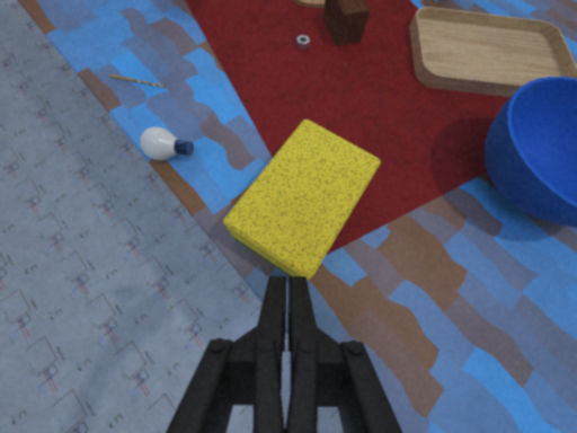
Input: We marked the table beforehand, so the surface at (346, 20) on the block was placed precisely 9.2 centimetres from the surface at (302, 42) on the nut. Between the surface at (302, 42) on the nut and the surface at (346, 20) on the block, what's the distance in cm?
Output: 9.2 centimetres.
